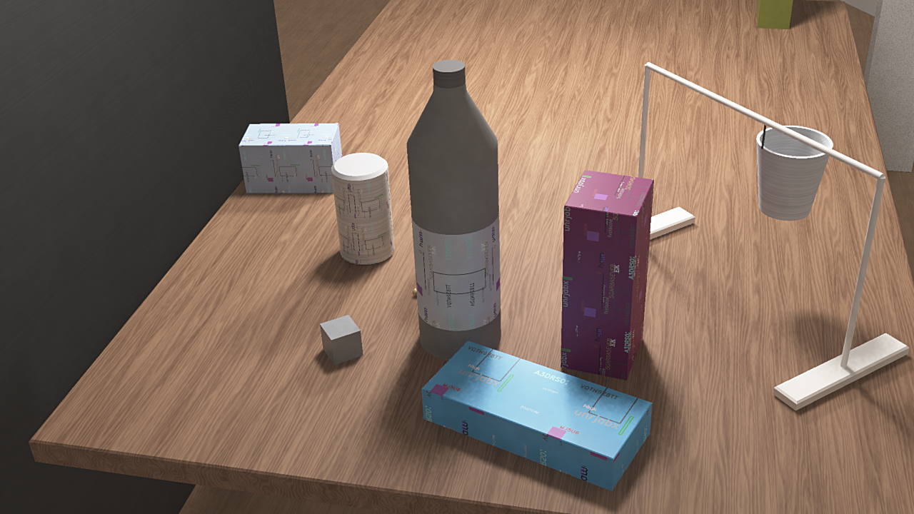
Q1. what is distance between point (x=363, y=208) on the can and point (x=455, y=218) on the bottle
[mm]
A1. ~236 mm.

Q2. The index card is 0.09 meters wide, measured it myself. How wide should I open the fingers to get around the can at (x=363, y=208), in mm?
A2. ~64 mm.

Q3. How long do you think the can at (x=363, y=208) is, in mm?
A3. ~134 mm.

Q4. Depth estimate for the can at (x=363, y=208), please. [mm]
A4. ~1220 mm.

